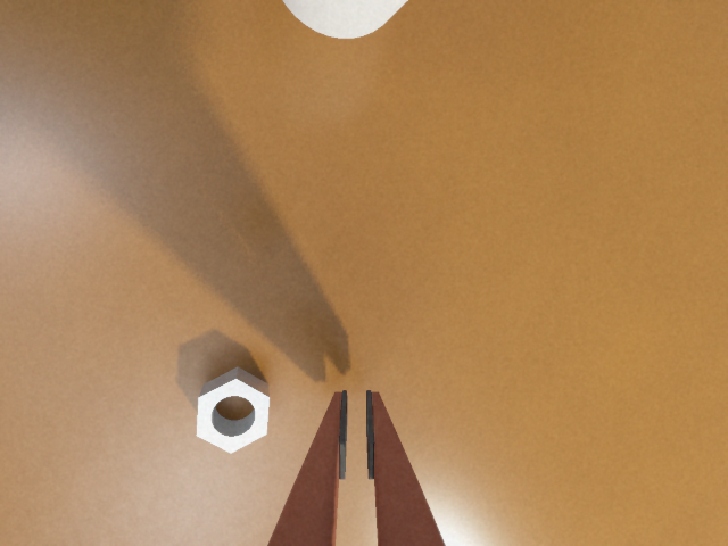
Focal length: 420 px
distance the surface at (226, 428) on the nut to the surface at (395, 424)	7 cm
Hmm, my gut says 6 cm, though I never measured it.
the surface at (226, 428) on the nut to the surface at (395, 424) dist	7 cm
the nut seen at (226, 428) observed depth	17 cm
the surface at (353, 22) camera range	15 cm
